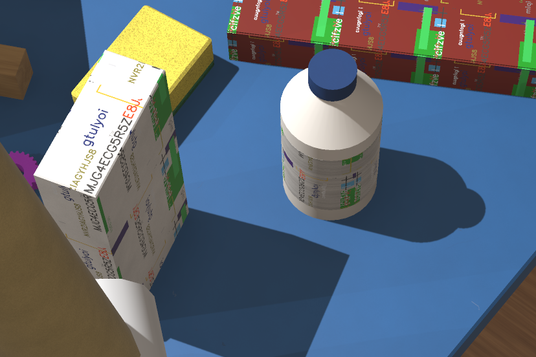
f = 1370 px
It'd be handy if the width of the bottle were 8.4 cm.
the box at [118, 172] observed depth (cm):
76.7
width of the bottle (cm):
6.4
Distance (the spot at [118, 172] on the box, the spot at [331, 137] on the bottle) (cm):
14.8
